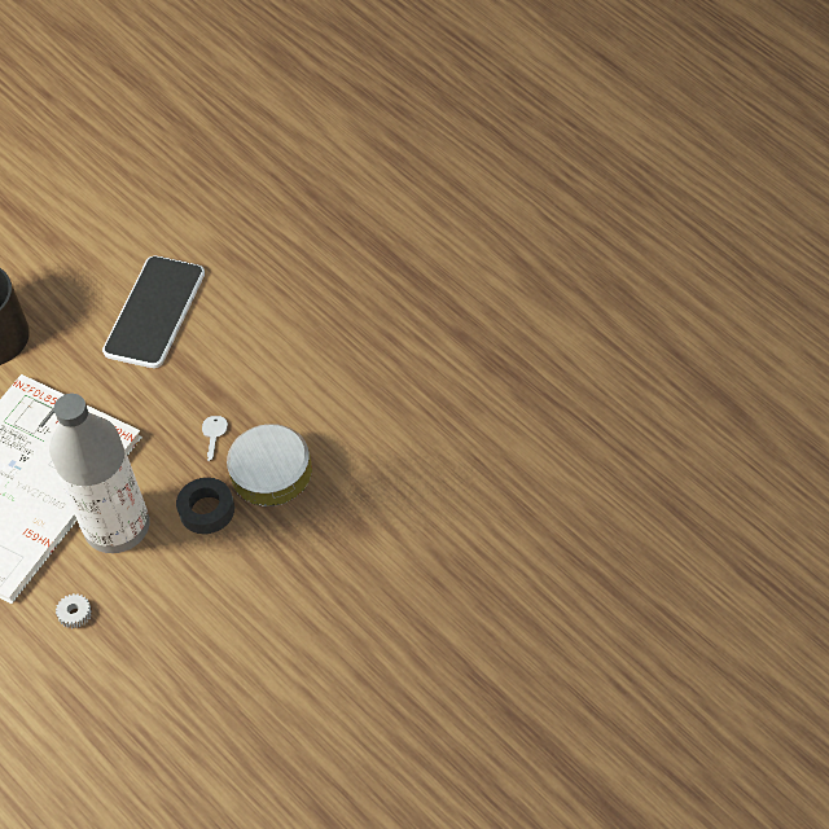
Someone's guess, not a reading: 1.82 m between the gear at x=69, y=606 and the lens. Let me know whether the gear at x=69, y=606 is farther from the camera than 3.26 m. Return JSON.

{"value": false}

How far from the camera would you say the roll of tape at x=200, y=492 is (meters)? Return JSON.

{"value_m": 2.17}

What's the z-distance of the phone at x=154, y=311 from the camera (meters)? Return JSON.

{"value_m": 2.3}

